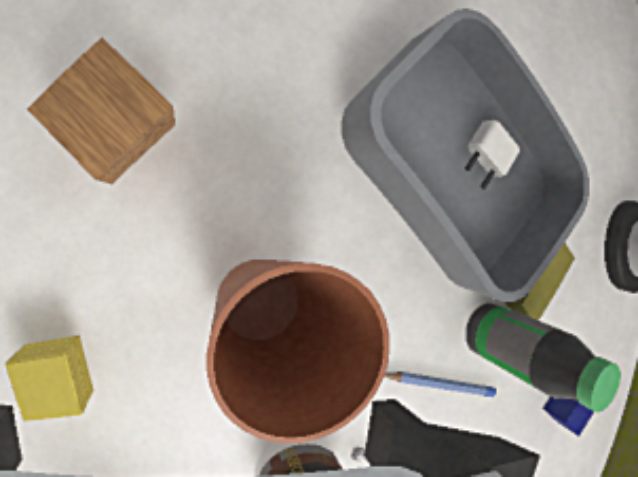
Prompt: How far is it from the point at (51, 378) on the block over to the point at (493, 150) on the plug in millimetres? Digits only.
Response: 334

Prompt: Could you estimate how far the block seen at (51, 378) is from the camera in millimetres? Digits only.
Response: 216

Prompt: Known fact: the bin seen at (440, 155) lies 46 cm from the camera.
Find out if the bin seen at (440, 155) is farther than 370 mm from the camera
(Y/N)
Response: Y

